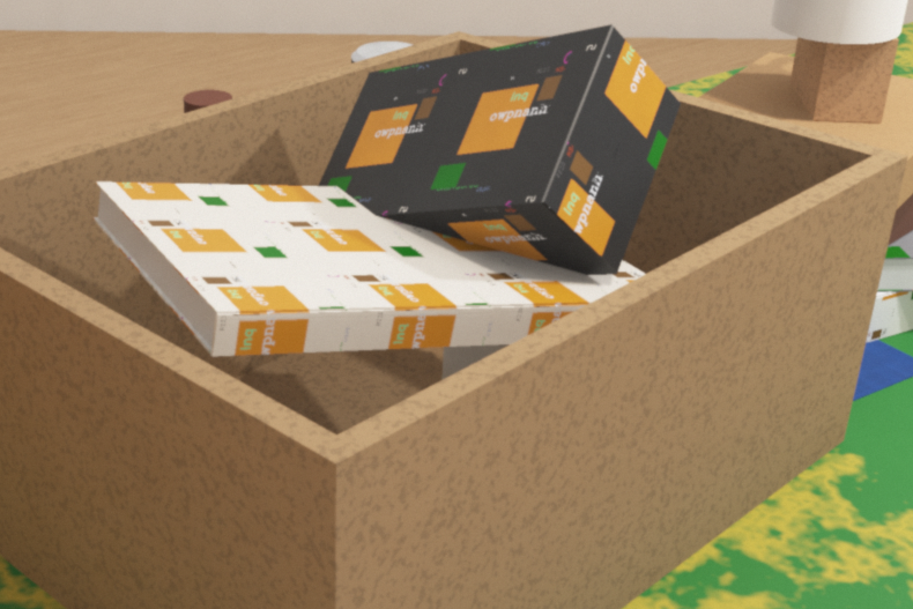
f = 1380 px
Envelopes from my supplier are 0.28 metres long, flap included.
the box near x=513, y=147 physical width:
0.1 metres
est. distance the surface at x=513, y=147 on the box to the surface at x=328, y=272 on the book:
0.11 metres
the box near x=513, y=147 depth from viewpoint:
0.64 metres
